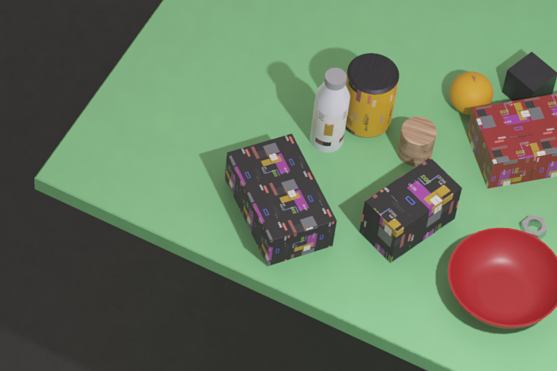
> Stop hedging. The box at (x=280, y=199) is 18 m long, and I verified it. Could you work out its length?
It looks closer to 0.17 m, so I'd double-check that 18 m.
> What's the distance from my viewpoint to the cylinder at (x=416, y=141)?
3.11 m.
